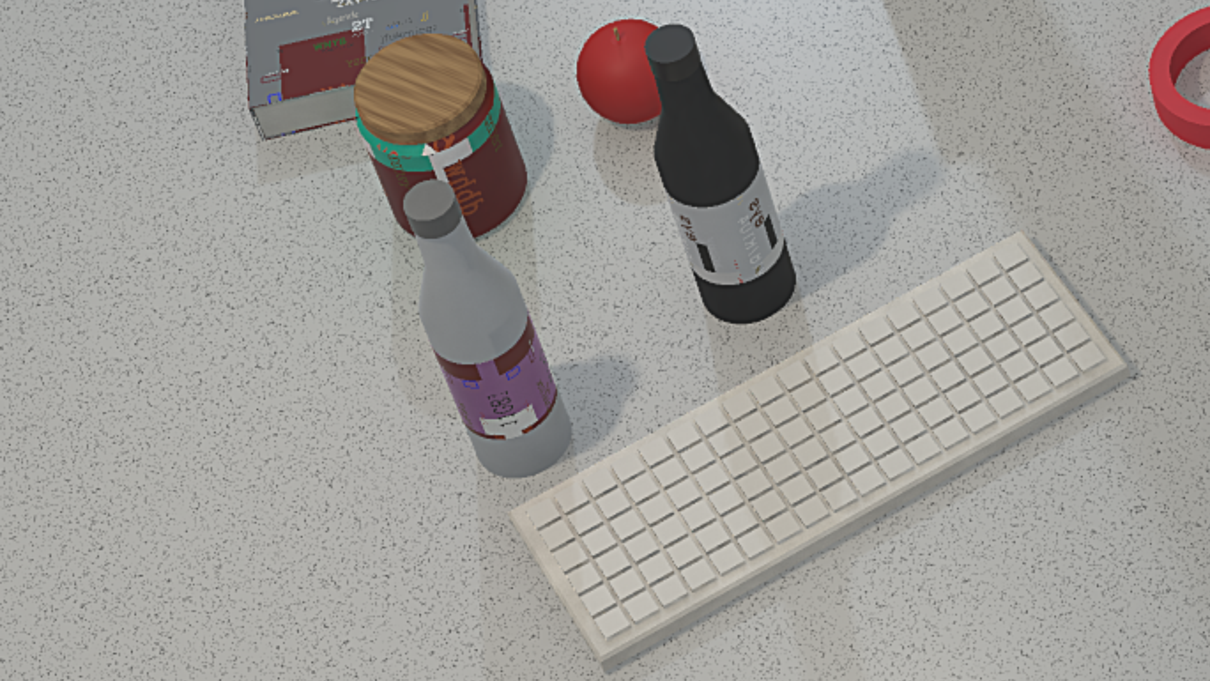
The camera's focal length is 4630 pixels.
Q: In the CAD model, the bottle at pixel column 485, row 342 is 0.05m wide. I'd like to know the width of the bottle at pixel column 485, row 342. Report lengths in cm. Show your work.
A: Physical span ≈ 5.0 cm, as given
So the width is 5.0 cm.
